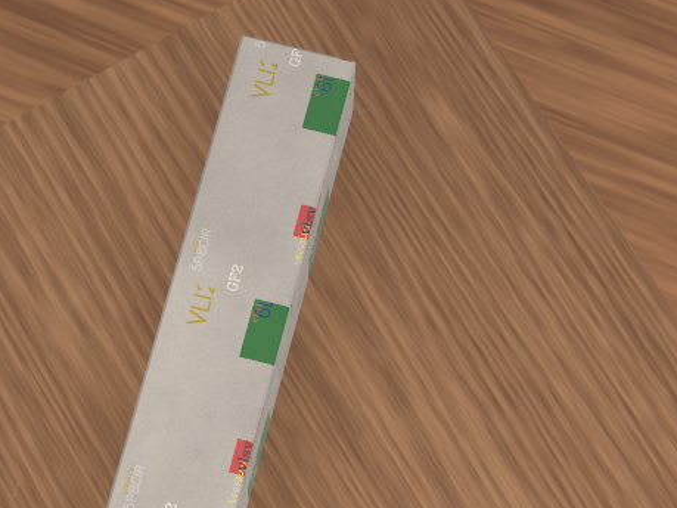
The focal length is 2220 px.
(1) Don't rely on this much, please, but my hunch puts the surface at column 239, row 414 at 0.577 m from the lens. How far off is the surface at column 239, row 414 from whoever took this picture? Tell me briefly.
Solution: The camera is separated from the surface at column 239, row 414 by 0.694 m.
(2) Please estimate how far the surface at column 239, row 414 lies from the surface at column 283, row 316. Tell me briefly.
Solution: The surface at column 239, row 414 and the surface at column 283, row 316 are 0.035 m apart.
